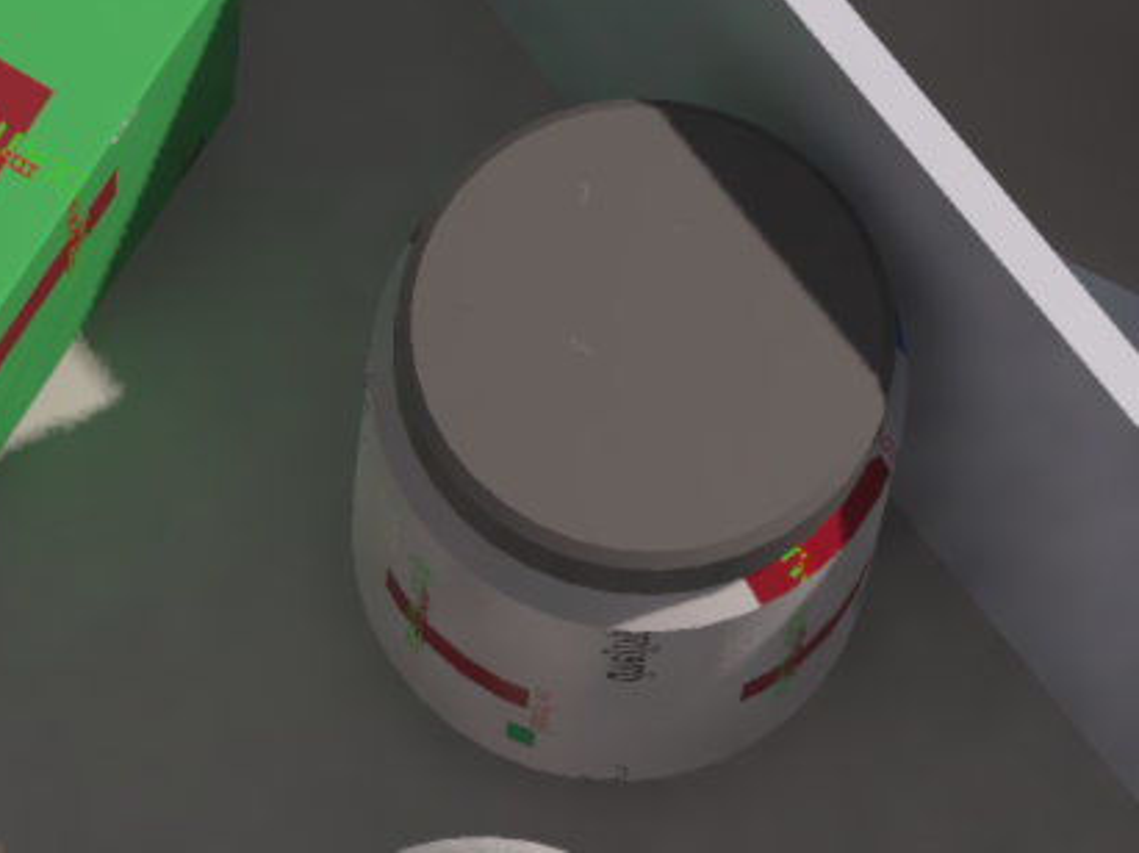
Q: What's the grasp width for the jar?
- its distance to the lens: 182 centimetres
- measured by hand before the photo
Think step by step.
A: Distance = 182.0 cm, as given
Endpoints: (367, 382), (884, 496)
Span in pixels = sqrt((884 - 367)**2 + (496 - 382)**2) = 529 px
Focal length ~ 11340 px
True span = distance * span in pixels / focal length = 182.0 * 529 / 11340 = 8.5 cm
